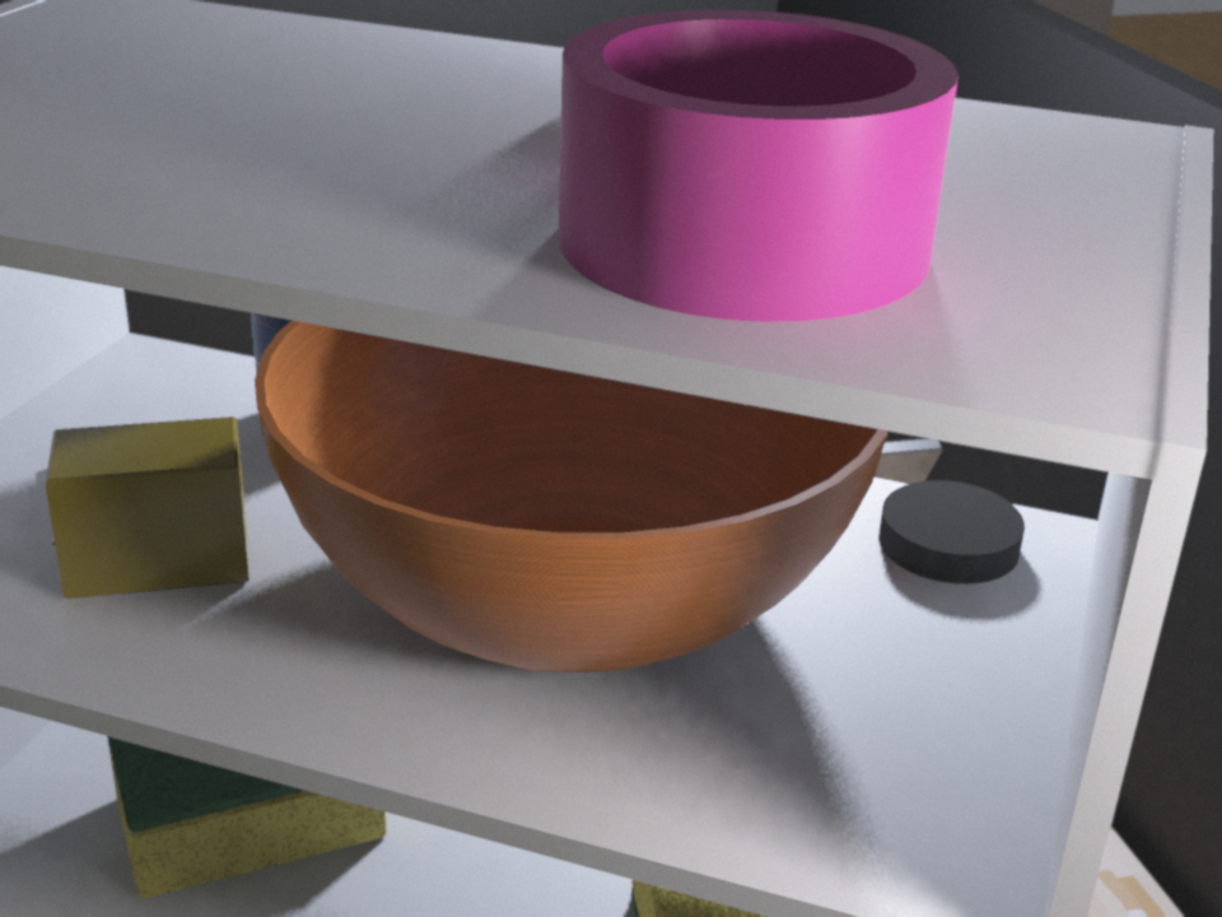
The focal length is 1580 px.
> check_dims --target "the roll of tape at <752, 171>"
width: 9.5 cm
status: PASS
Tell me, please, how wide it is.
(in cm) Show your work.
Real size = 9.5 cm, as given
So the width is 9.5 cm.
